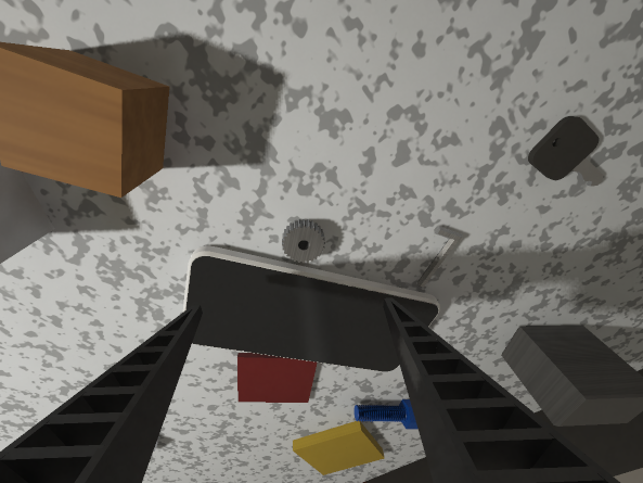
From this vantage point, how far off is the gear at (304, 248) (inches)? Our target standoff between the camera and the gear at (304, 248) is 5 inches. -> Somewhere near 5.6 inches.
